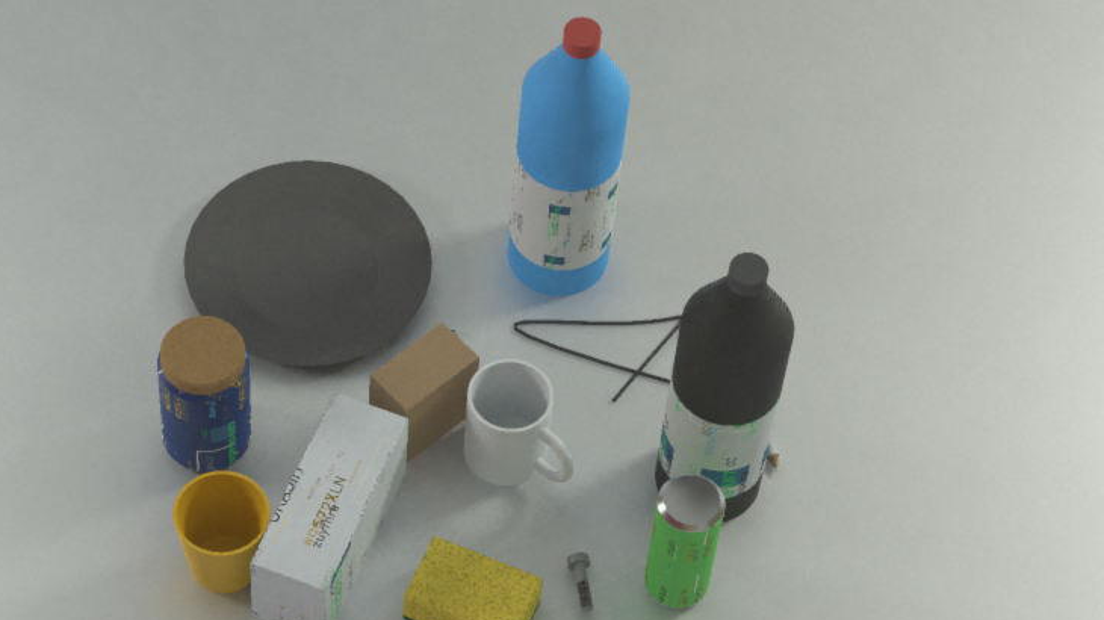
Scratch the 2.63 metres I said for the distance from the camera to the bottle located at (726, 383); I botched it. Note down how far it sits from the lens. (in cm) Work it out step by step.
Physical size ~ 8.6 cm
Endpoints: (672, 372), (780, 396)
Size in the image = sqrt((780 - 672)**2 + (396 - 372)**2) = 111 px
Focal length ~ 3340 px
Depth = focal length * physical size / size in the image = 3340 * 8.6 / 111 = 258.8 cm
